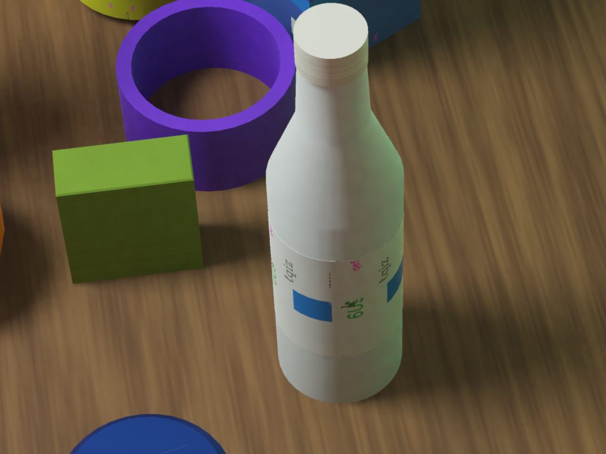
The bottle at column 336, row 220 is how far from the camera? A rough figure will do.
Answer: About 94 cm
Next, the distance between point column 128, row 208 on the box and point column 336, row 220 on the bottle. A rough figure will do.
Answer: About 15 cm
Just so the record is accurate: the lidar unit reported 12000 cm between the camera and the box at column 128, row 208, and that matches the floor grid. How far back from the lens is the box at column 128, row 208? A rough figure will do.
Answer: About 106 cm, going by the photo. Is 12000 cm a typo?
